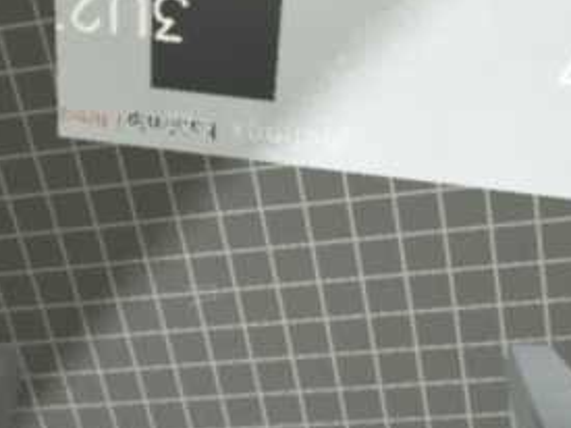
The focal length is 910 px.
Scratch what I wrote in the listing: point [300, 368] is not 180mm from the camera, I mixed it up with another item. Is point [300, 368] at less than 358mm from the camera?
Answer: Yes.
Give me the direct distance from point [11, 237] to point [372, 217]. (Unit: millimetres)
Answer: 96mm.
